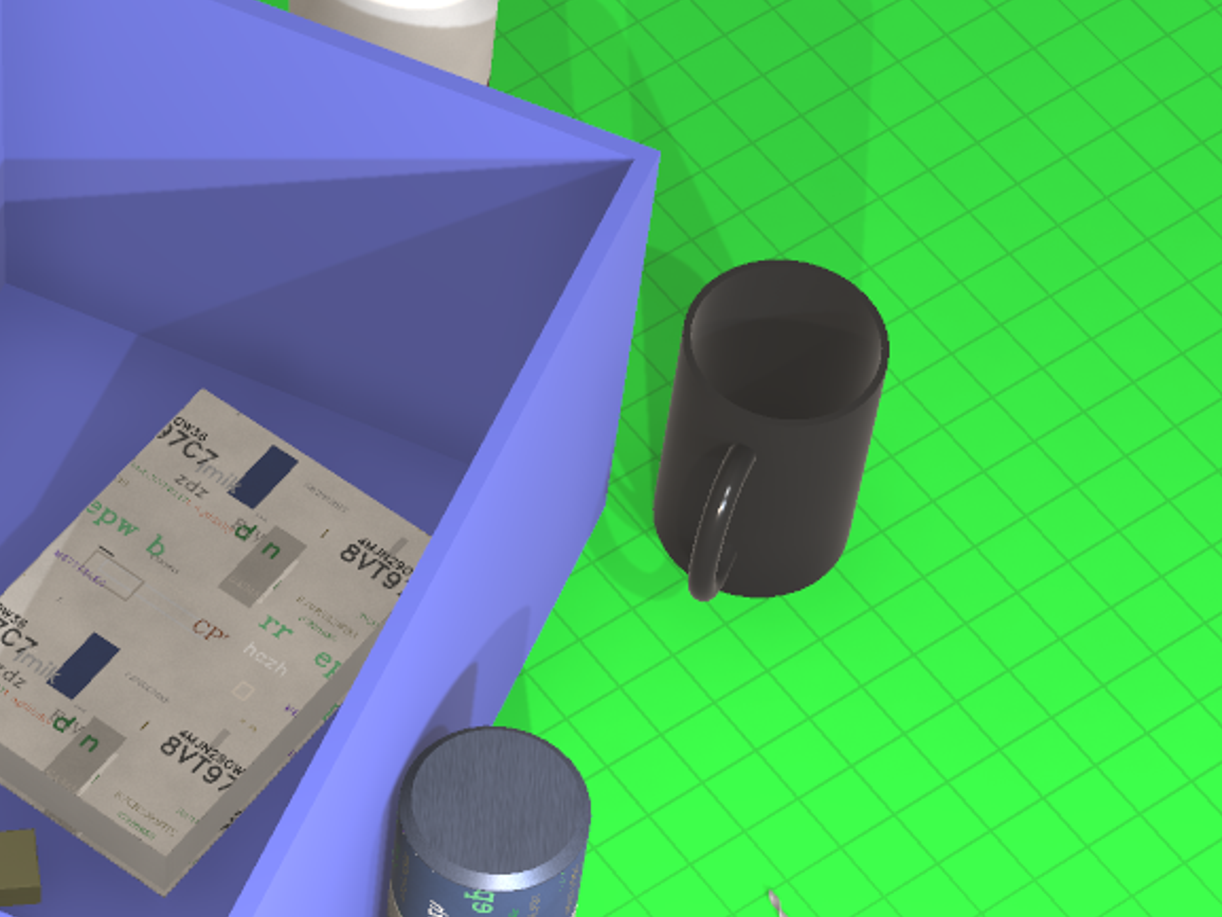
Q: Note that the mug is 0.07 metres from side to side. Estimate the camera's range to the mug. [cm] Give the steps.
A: Real span: about 7.0 cm (from the question)
Edges: (667, 415), (867, 452)
Span in the image = sqrt((867 - 667)^2 + (452 - 415)^2) = 203 px
Focal length: about 5180 px
Distance = focal length * real span / span in the image = 5180 * 7.0 / 203 = 178.6 cm
